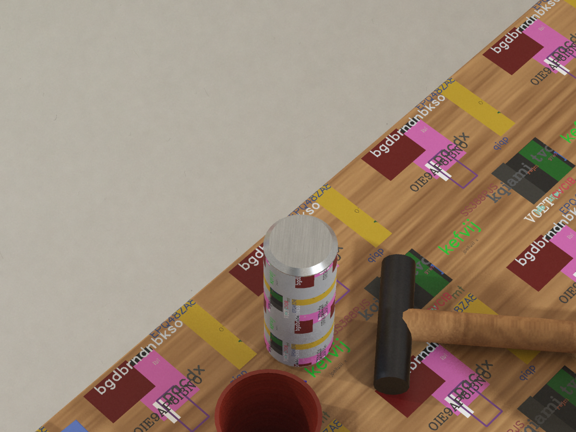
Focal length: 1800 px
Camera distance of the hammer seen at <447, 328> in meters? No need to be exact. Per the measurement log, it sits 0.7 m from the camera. 0.7
